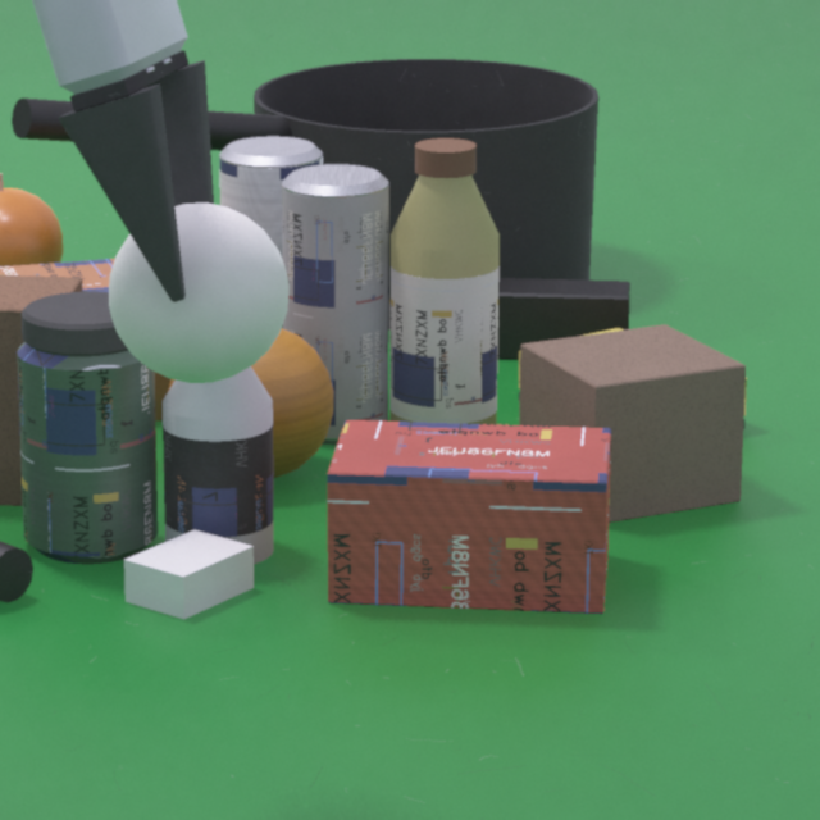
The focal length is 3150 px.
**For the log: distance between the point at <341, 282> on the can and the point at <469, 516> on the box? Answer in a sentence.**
The point at <341, 282> on the can and the point at <469, 516> on the box are 0.23 metres apart.

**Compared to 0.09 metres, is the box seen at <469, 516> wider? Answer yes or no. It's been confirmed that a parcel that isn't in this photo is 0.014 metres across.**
Yes.

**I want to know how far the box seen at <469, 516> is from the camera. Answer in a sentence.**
Measured from the camera, the box seen at <469, 516> is 1.36 metres away.

